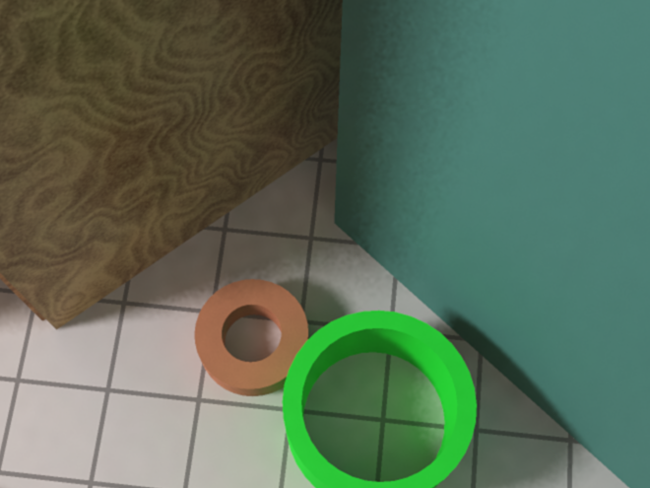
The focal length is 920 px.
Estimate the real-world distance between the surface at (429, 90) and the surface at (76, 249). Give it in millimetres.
The distance is about 204 millimetres.
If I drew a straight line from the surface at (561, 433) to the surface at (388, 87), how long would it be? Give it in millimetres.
Roughly 230 millimetres in a straight line.
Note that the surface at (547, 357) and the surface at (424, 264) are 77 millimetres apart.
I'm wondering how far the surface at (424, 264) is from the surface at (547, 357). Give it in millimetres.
No need to estimate: it's 77 millimetres.
